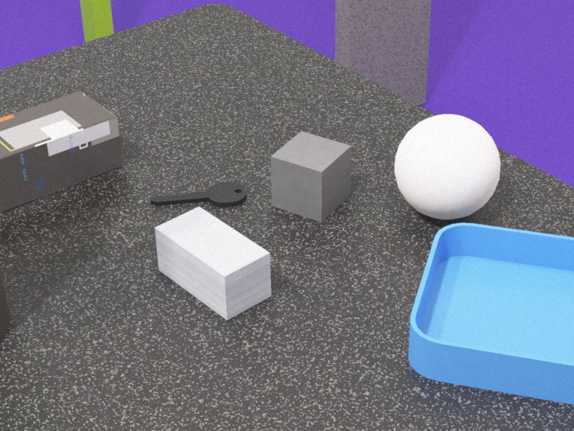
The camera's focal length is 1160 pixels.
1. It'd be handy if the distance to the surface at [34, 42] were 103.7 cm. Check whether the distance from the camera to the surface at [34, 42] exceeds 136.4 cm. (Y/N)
Y
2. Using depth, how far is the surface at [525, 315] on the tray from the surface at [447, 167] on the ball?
8.9 cm
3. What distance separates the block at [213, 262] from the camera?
56 cm
